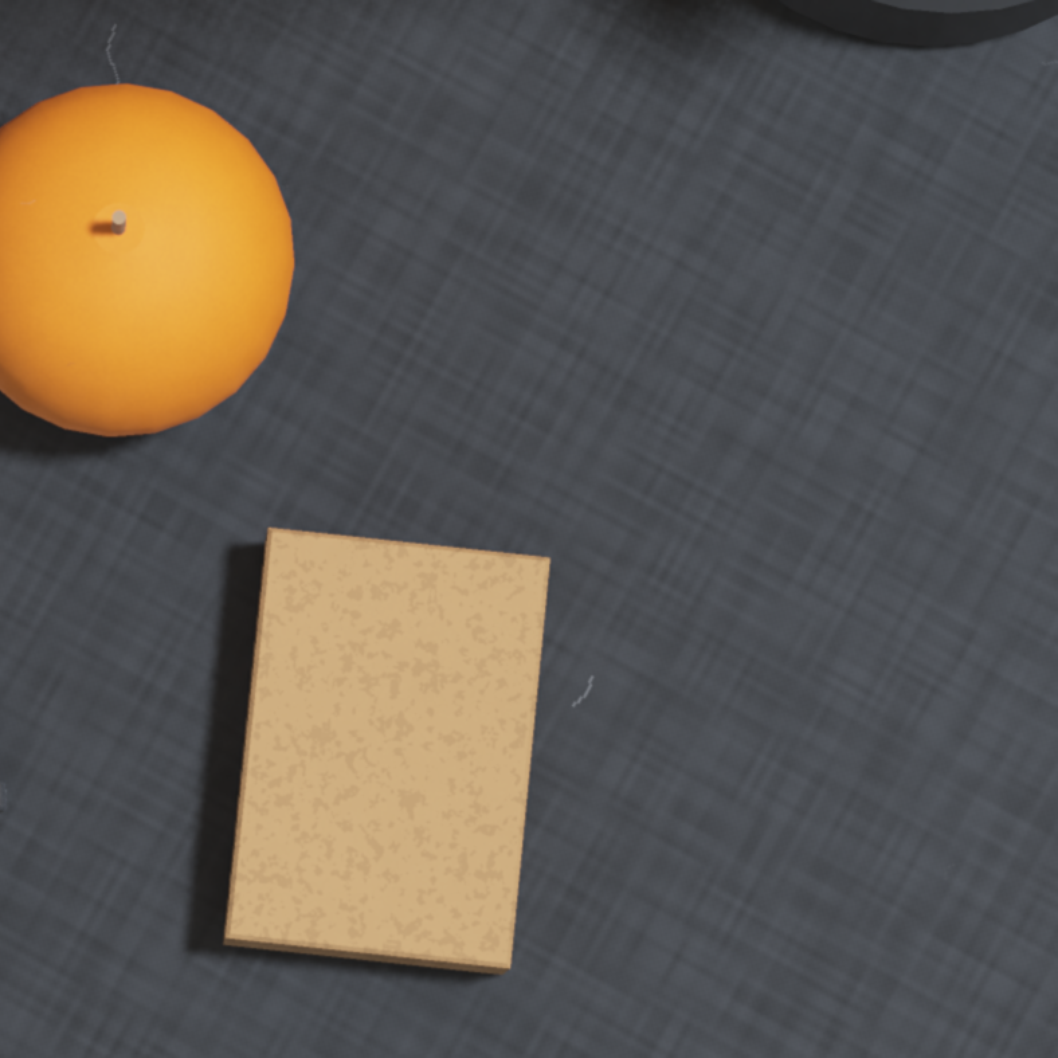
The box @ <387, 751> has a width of 52 millimetres.
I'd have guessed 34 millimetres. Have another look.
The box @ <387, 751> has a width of 52 millimetres.
